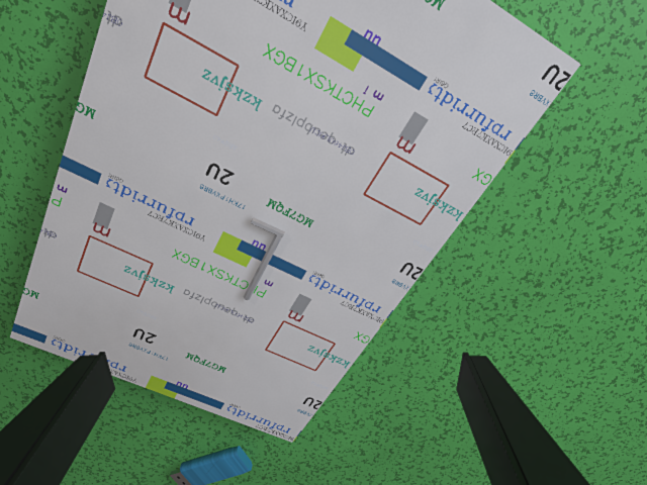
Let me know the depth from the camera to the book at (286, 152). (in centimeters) The camera sees the book at (286, 152) at a depth of 16.7 cm.
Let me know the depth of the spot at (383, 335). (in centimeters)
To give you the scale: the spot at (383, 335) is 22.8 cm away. Along the camera's viewing axis, the spot at (383, 335) is 22.8 cm out.
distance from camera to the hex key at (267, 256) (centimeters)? Relative to the camera, the hex key at (267, 256) sits at a depth of 18.4 cm.
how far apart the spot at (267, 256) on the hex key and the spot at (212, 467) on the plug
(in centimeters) A string stretched from the spot at (267, 256) on the hex key to the spot at (212, 467) on the plug would measure 16.1 cm.
